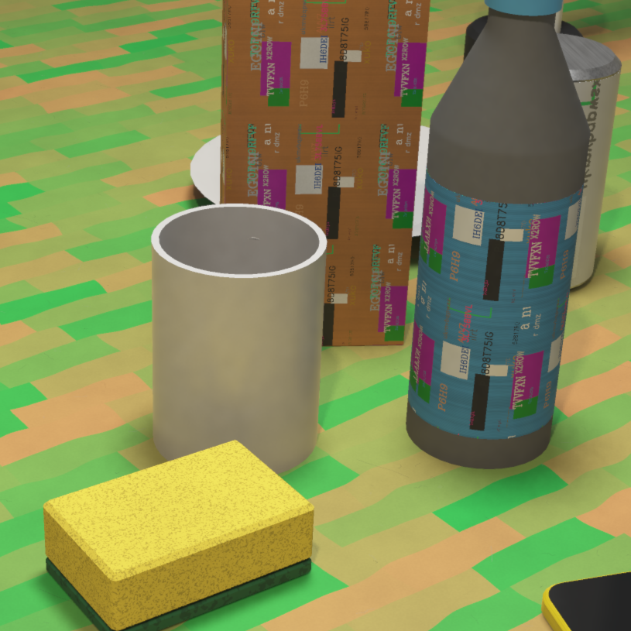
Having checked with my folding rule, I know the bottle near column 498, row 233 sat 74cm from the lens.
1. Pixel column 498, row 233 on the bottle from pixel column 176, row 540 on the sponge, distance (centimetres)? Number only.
20.8
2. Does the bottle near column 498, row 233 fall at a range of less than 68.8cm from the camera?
No
